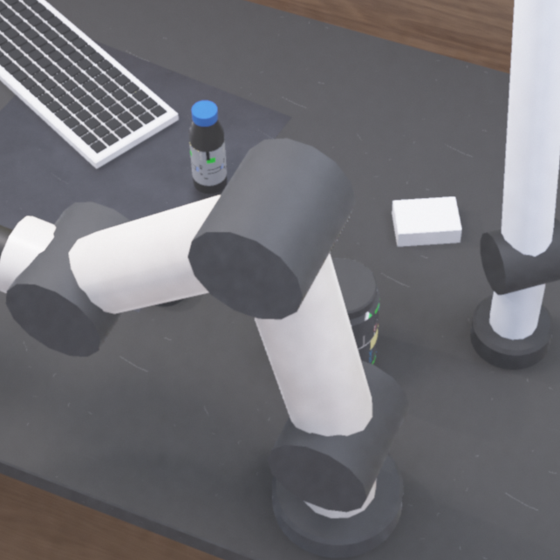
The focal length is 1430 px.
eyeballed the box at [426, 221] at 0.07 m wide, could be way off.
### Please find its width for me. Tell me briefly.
Around 0.08 m across.

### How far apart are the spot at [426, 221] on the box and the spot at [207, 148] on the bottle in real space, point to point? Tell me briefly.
Somewhere around 0.27 m.

